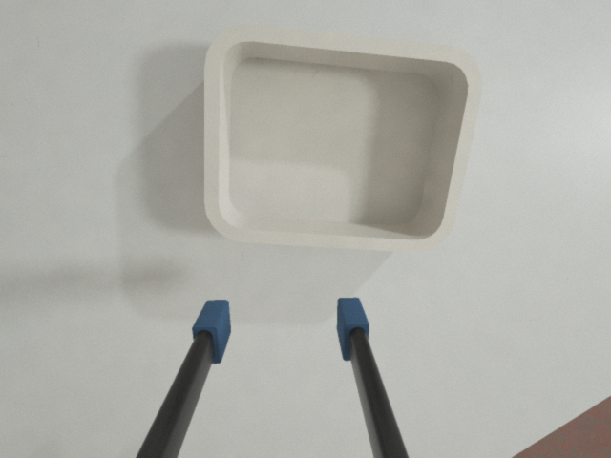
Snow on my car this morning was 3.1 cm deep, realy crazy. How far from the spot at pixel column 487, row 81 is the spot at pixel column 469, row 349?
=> about 17 cm
